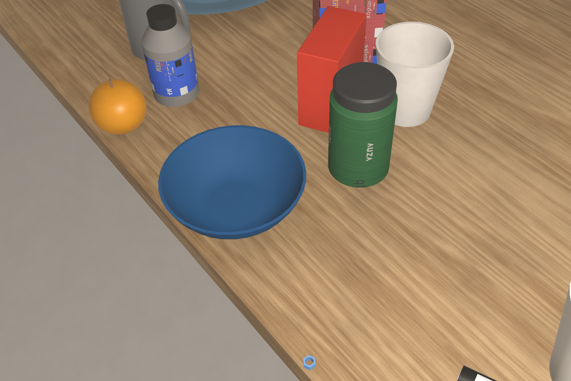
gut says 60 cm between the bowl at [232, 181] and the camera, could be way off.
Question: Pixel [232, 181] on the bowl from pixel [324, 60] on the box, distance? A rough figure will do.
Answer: about 15 cm

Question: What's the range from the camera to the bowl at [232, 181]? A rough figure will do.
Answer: about 68 cm

